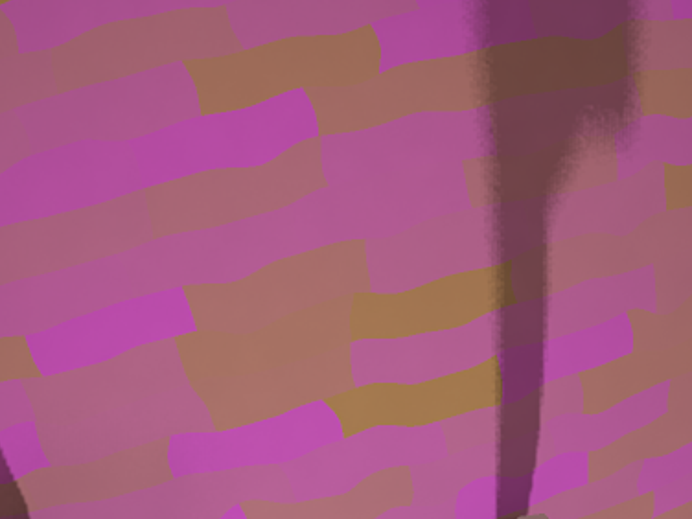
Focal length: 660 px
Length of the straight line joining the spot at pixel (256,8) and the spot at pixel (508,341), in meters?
0.065
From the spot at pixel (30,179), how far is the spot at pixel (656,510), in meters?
0.134
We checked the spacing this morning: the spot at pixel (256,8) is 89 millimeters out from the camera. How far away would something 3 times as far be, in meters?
0.267
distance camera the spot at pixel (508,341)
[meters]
0.106
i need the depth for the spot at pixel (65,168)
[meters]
0.089
